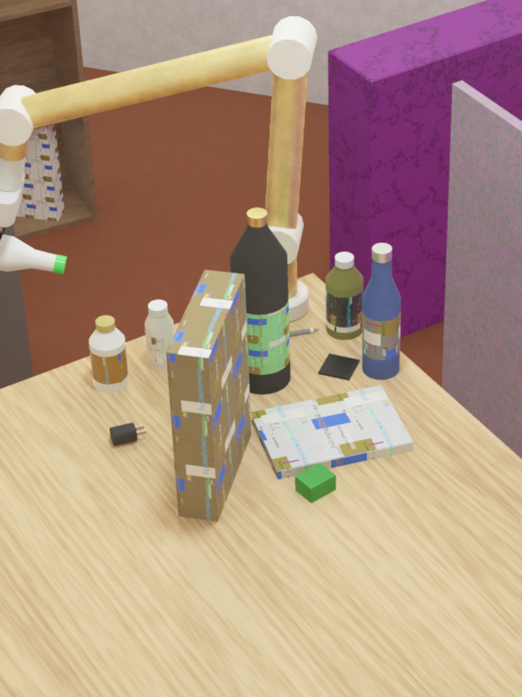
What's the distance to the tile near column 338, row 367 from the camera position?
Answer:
Approximately 2.99 metres.
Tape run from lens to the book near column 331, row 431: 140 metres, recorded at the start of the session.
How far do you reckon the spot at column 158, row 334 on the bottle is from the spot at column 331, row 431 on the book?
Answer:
Just about 0.33 metres.
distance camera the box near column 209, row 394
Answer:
Estimated at 2.58 metres.
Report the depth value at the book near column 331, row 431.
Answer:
Roughly 2.85 metres. The 140 metres figure must have the wrong number or unit.
